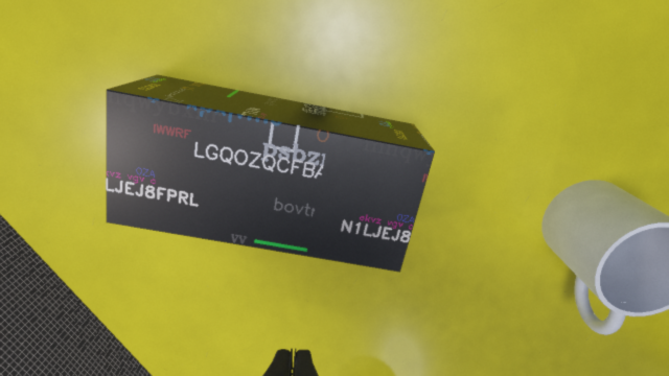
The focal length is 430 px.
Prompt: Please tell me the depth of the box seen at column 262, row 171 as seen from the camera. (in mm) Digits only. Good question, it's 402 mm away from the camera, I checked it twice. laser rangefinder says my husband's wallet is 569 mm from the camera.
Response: 402

